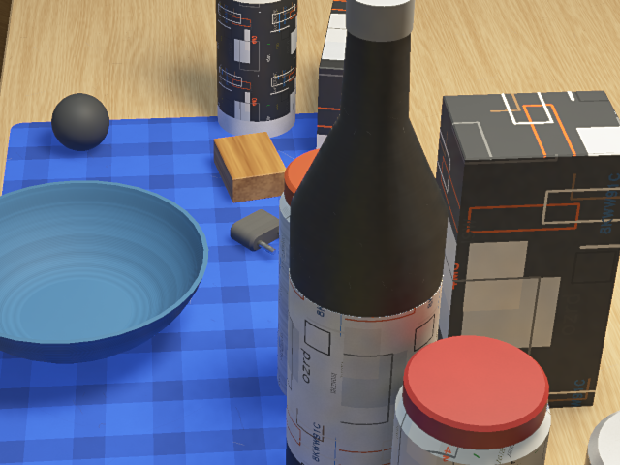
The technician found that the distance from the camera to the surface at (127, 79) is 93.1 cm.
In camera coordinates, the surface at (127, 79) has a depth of 93.1 cm.
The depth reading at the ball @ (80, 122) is 83.7 cm.
